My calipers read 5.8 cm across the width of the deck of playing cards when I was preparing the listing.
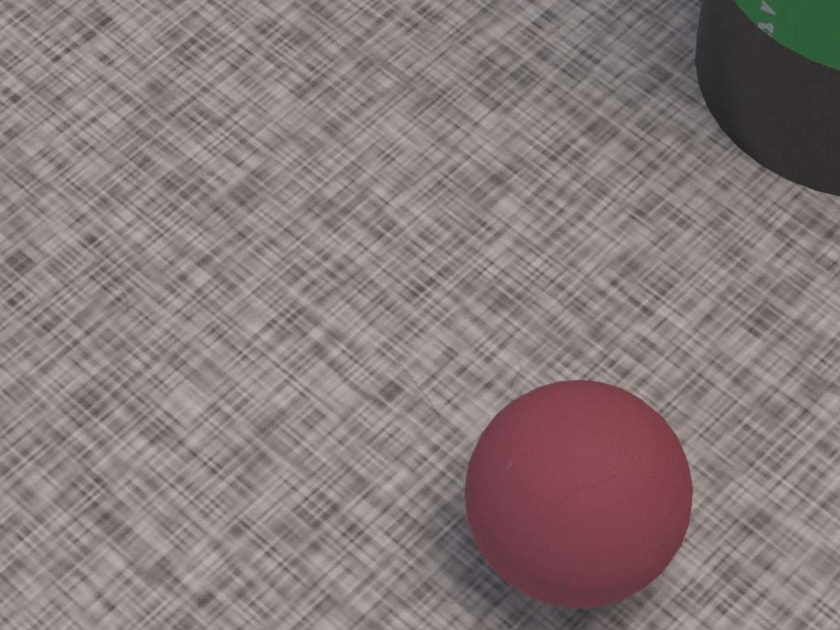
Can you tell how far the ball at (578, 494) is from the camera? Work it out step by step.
True size ≈ 4.2 cm
Edges: (465, 479), (691, 508)
Size in the image = √((691 − 465)² + (508 − 479)²) = 228 px
Focal length ≈ 2460 px
Depth = focal length × true size / size in the image = 2460 × 4.2 / 228 = 45.3 cm
